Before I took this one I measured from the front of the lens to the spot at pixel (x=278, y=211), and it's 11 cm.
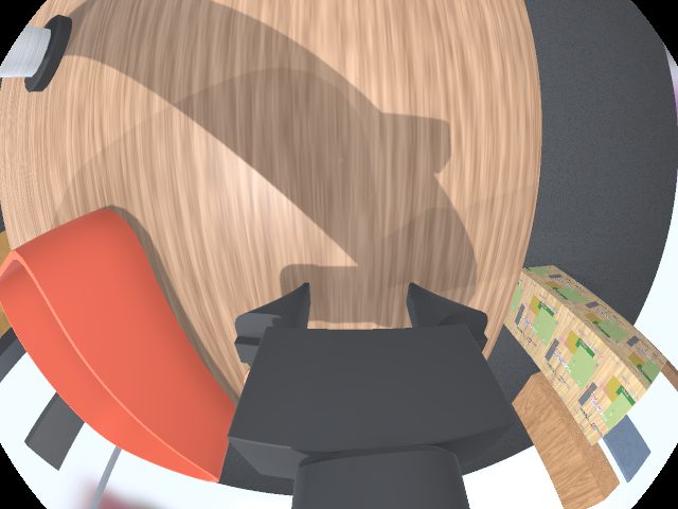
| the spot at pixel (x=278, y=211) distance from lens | 11 cm |
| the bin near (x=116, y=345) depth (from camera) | 8 cm |
